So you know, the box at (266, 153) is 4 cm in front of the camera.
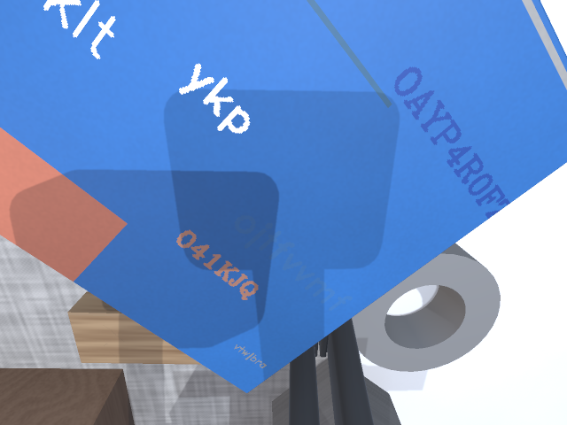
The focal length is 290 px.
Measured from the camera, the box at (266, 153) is 4 cm away.
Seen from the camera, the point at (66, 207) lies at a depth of 4 cm.
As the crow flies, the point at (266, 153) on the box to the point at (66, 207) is 3 cm.
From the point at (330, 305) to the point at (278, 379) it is 9 cm.
